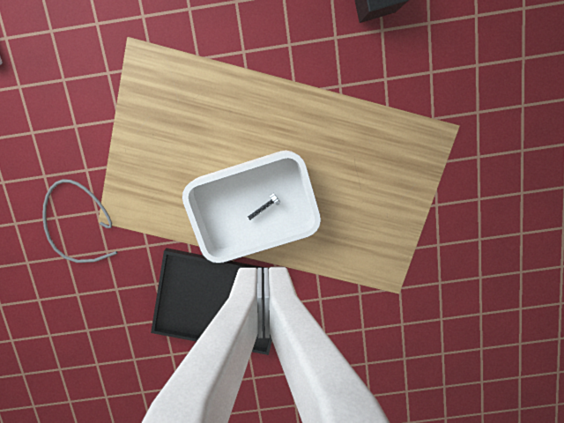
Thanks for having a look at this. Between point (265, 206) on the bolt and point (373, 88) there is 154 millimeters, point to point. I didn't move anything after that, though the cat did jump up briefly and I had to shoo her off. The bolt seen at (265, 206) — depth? approximately 358 millimeters
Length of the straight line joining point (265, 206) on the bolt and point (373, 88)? 154 millimeters
